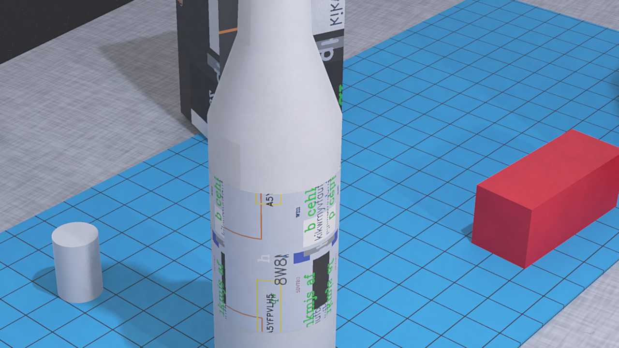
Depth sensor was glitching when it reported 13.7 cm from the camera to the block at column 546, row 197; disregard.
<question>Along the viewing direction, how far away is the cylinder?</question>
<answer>64.2 cm</answer>
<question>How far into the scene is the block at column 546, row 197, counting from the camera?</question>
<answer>68 cm</answer>
